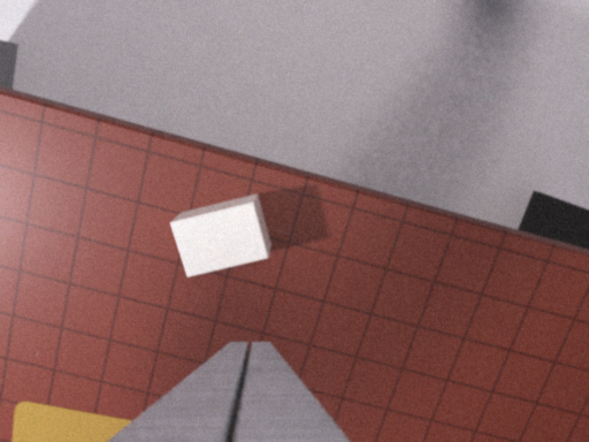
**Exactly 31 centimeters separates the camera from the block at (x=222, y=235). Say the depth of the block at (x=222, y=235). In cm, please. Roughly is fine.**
31 centimeters

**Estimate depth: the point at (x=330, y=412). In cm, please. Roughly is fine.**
38 centimeters

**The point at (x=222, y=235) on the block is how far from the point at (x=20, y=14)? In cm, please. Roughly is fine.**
82 centimeters

